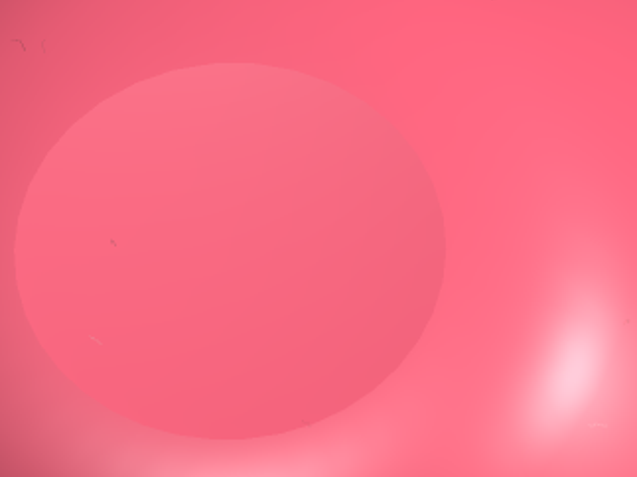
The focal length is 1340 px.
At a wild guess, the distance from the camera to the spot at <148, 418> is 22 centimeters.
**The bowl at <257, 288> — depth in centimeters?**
The distance from the camera to the bowl at <257, 288> is 15 centimeters.

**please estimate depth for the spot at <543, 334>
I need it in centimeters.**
The camera sees the spot at <543, 334> at a depth of 15 centimeters.

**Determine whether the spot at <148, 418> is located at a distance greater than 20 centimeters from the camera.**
no

